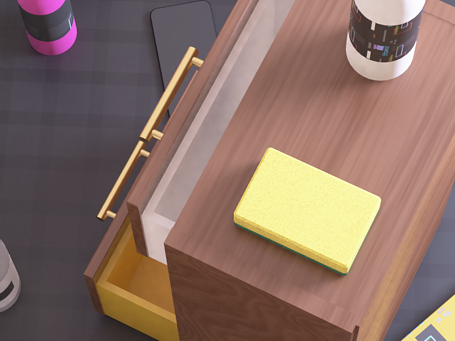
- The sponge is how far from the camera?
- 1.43 m
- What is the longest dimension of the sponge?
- 0.11 m
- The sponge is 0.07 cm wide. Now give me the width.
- I think there's been a mix-up: it looks like 0.07 m, not 0.07 cm.
